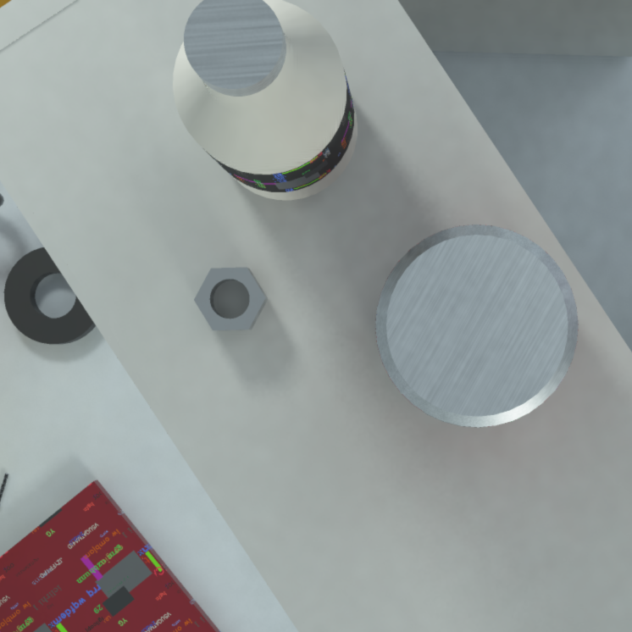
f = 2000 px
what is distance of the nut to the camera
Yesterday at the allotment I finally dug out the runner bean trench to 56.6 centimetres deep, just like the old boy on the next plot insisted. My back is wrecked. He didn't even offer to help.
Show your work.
Physical size ≈ 2.7 cm
Endpoints: (202, 283), (259, 314)
Size in the image = √((259 - 202)² + (314 - 283)²) = 65 px
Depth = focal length × physical size / size in the image = 2000 × 2.7 / 65 = 83.1 cm
